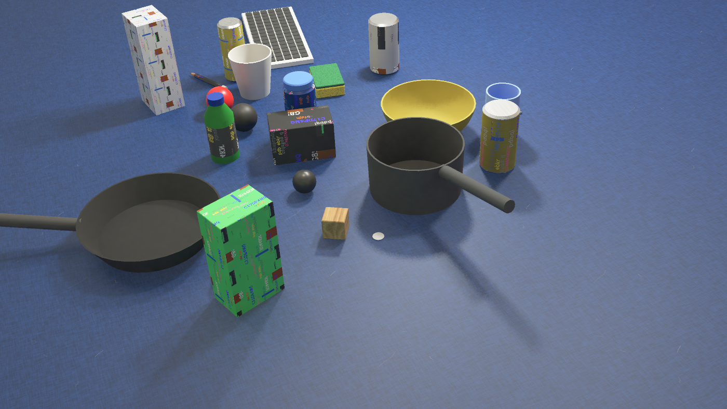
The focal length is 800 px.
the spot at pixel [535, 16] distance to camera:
1.99 m
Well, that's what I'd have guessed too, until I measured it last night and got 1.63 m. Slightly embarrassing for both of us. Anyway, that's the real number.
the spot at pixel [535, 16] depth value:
1.63 m
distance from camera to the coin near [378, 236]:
1.1 m
